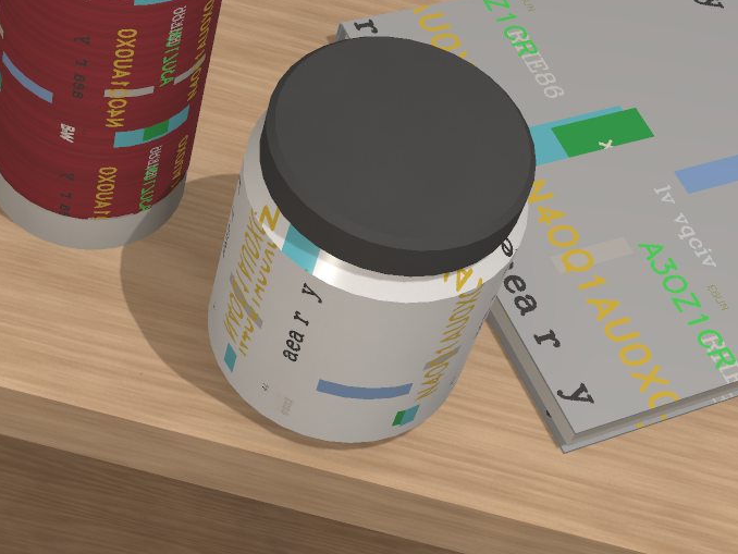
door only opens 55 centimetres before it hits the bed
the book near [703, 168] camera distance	57.4 centimetres
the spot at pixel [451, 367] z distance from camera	48.2 centimetres
